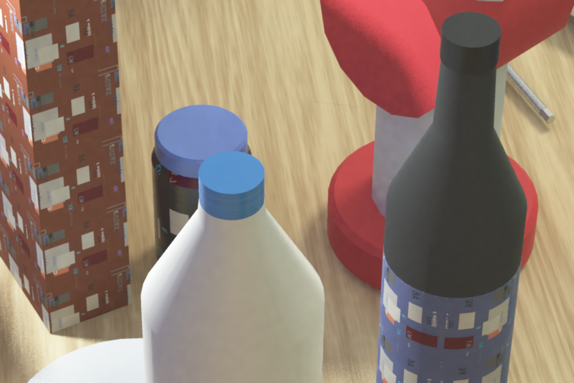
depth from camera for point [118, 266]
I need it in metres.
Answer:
1.286 metres
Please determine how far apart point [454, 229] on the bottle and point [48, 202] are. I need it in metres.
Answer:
0.272 metres
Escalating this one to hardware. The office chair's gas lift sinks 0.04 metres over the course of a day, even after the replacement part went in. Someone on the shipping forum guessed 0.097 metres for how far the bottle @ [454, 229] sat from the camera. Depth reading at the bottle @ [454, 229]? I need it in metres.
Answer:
1.078 metres
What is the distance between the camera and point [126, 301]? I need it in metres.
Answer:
1.308 metres
